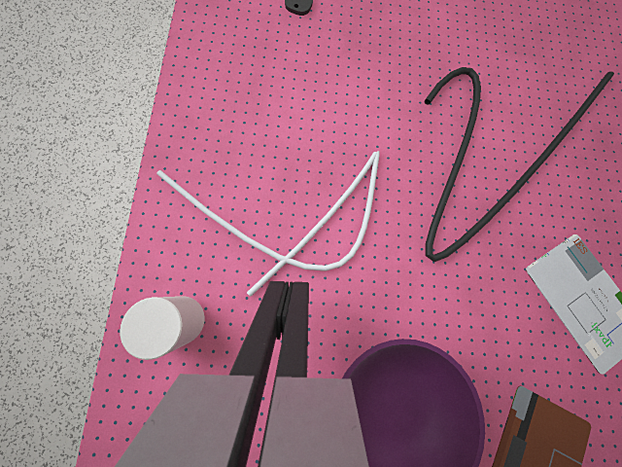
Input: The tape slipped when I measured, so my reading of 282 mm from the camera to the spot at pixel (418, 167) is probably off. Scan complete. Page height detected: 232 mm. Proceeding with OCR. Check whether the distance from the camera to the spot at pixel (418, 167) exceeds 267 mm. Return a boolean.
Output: false
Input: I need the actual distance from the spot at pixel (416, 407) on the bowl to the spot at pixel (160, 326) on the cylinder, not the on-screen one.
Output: The straight-line distance between the spot at pixel (416, 407) on the bowl and the spot at pixel (160, 326) on the cylinder is 162 mm.
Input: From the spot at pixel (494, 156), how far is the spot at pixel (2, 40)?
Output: A string stretched from the spot at pixel (494, 156) to the spot at pixel (2, 40) would measure 1483 mm.
